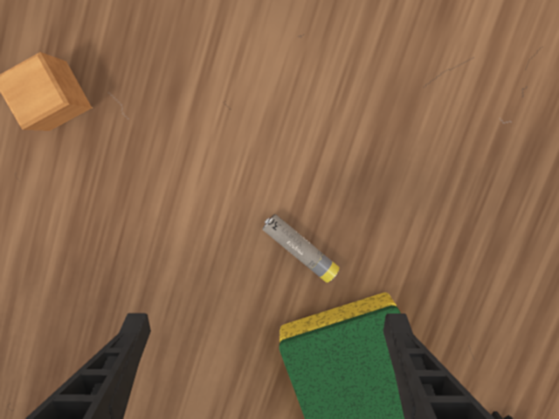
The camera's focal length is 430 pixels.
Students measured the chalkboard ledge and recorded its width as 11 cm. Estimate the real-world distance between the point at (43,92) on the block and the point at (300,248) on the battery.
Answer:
About 14 cm.
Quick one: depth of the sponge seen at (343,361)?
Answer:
About 21.1 cm.
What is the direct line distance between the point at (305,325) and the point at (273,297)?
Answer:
About 2.3 cm.
